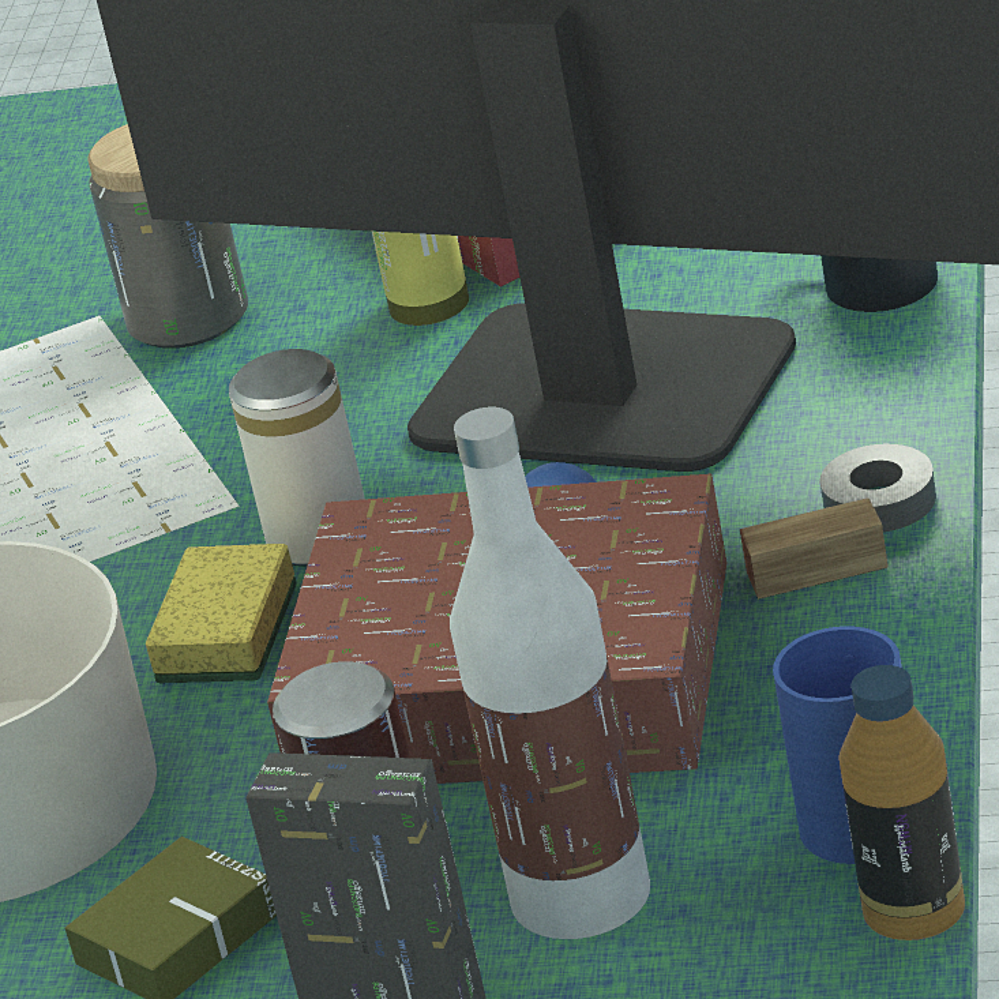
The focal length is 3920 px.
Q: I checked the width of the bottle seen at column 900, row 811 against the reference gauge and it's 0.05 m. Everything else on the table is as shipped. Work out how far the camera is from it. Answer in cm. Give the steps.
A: True size = 5.0 cm (given)
Edge pixels: (846, 809), (950, 795)
Size in the image = sqrt((950 - 846)^2 + (809 - 795)^2) = 105 px
Depth = focal length * true size / size in the image = 3920 * 5.0 / 105 = 186.7 cm
